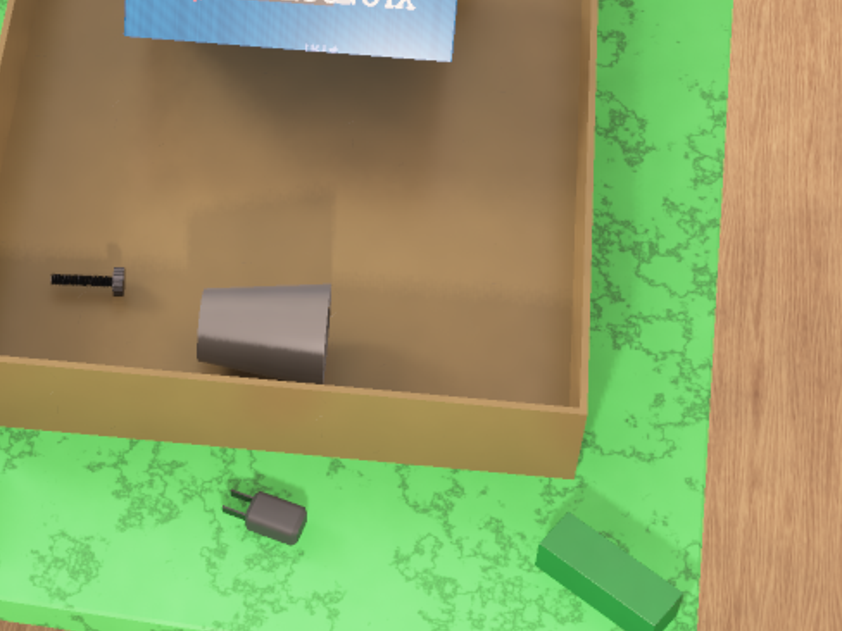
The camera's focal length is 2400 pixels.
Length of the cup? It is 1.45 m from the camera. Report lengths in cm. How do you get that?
Depth = 145.0 cm, as given
Opposite edges: (198, 323), (327, 335)
Size in pixels = √((327 − 198)² + (335 − 323)²) = 130 px
Actual size = depth × size in pixels / focal length = 145.0 × 130 / 2400 = 7.9 cm
